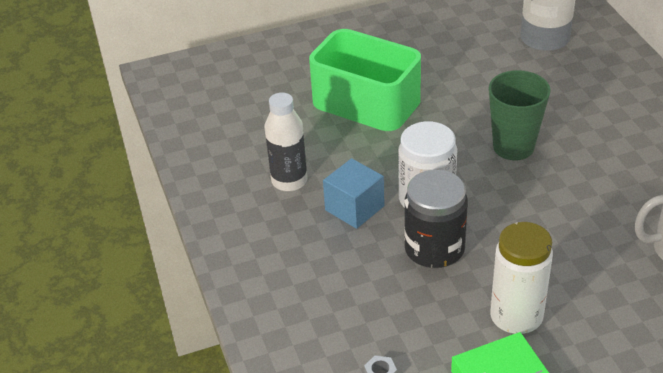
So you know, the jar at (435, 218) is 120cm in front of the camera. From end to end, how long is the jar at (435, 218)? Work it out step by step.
Distance = 120.0 cm (from the question)
Endpoints: (435, 169), (435, 267)
Span in the image = 267 − 169 = 98 px
Focal length ≈ 1050 px
True span = distance × span in the image / focal length = 120.0 × 98 / 1050 = 11.2 cm
